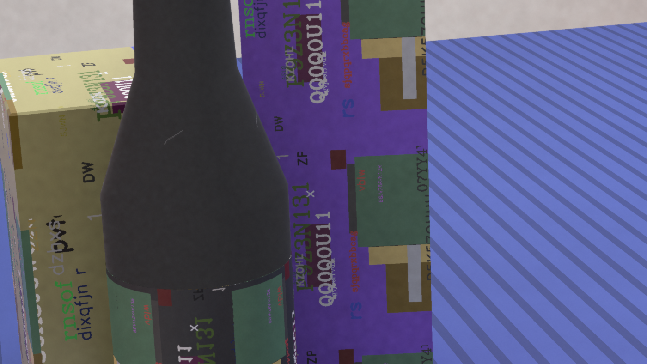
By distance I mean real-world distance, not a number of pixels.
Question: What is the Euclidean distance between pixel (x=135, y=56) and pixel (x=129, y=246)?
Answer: It comes to 5.9 cm.

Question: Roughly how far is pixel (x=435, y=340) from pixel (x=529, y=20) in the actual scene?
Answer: Somewhere around 243.2 cm.

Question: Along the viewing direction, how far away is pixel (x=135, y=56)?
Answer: That's 48 cm.

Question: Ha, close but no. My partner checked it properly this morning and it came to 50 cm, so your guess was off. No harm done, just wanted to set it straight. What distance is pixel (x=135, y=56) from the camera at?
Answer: The answer is 50 cm.

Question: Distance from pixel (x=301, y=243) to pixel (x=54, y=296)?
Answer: 9.1 cm

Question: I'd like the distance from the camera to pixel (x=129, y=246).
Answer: 49.8 cm.

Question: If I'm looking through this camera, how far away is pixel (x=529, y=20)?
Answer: It's 323 cm away.

